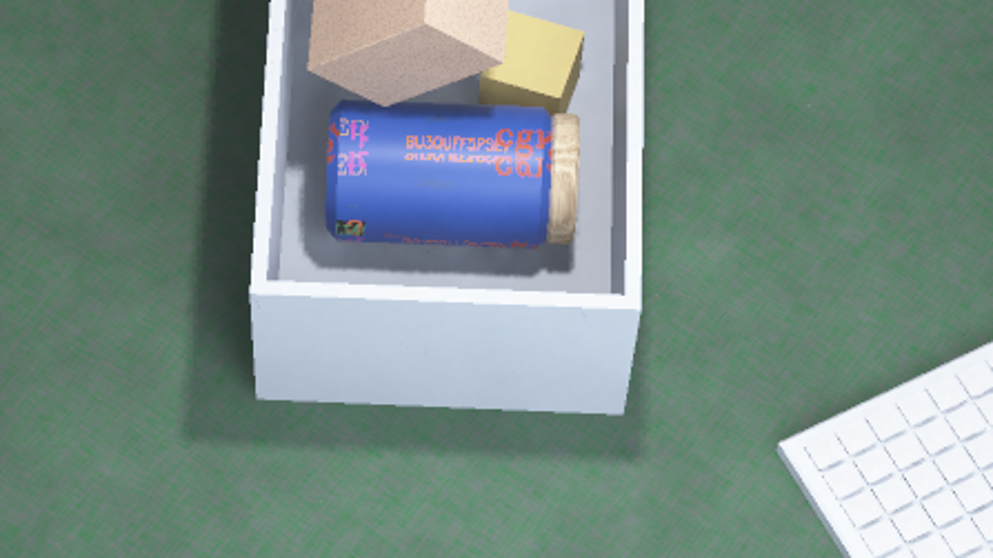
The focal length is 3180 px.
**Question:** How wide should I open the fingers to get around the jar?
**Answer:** Roughly 7 cm

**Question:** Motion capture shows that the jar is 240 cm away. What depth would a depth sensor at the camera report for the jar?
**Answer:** 240 cm

